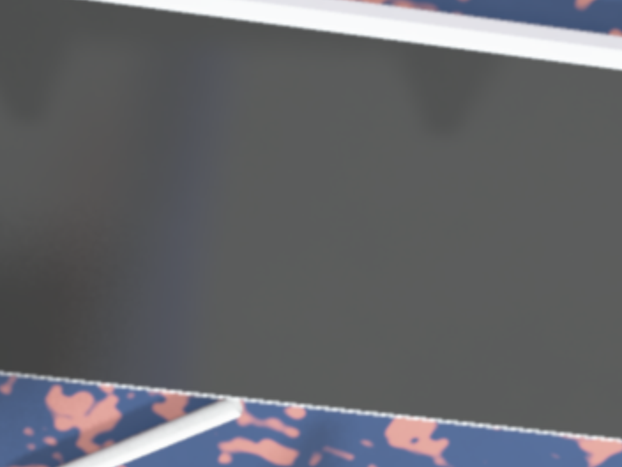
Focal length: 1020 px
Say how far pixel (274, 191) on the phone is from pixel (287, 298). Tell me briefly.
Close to 2.1 cm.
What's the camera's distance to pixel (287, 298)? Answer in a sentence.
Its depth is about 16.5 cm.
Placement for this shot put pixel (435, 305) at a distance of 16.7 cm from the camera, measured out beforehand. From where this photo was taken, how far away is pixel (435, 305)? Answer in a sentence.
The depth is 16.7 cm.
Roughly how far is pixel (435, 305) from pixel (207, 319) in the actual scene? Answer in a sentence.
I get 3.7 cm.
